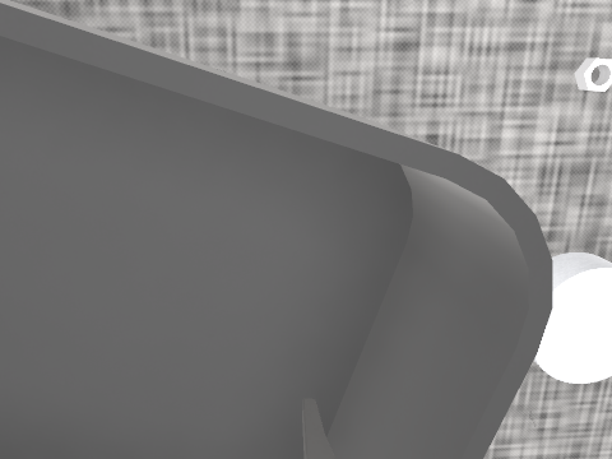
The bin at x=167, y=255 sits 171 mm from the camera.
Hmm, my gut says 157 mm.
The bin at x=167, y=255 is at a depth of 171 mm.
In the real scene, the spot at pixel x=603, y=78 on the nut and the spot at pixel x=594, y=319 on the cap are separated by 79 mm, point to point.
